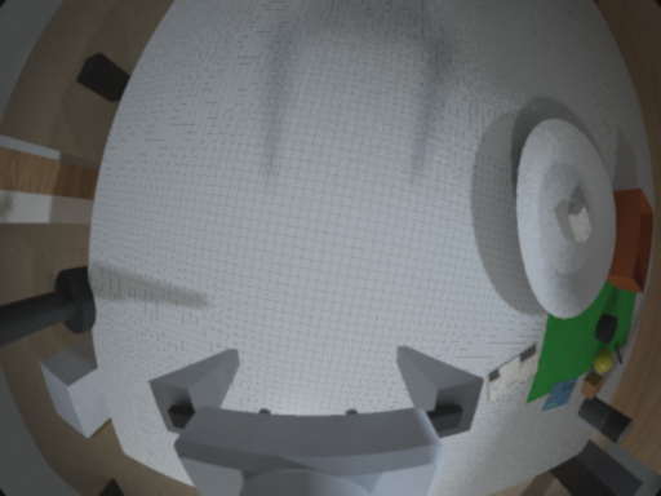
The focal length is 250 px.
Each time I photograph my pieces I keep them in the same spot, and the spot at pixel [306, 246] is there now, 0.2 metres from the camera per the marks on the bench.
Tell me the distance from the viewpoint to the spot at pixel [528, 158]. 0.184 metres.
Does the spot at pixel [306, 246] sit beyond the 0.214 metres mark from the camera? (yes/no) No.
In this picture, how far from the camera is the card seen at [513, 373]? 0.212 metres.
